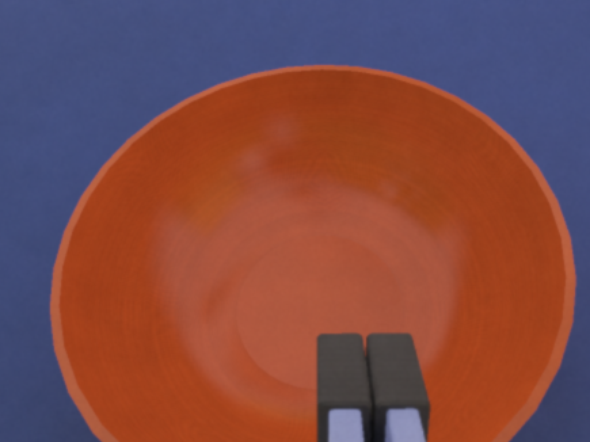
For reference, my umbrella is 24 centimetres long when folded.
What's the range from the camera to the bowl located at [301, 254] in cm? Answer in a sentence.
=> The bowl located at [301, 254] sits about 25 centimetres away.
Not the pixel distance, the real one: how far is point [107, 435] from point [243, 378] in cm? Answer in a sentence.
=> It's about 7 centimetres.
